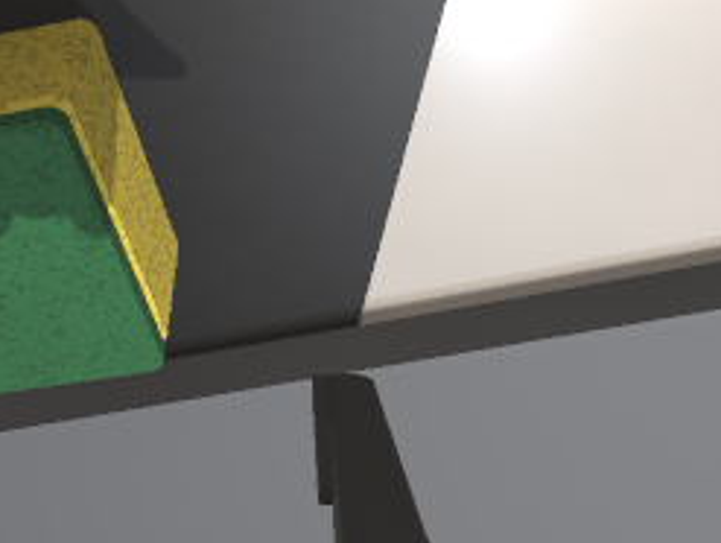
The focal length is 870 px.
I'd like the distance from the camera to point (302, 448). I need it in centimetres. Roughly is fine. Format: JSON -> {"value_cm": 24}
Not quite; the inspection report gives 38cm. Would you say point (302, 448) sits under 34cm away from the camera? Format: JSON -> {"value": false}
